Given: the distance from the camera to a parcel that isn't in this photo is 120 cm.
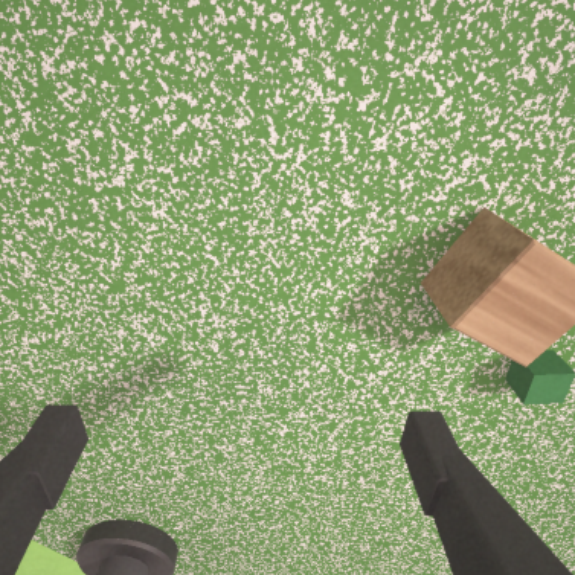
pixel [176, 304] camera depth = 23 cm.
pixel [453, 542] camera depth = 9.6 cm.
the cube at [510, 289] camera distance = 17.7 cm.
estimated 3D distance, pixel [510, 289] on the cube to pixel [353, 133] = 9.7 cm.
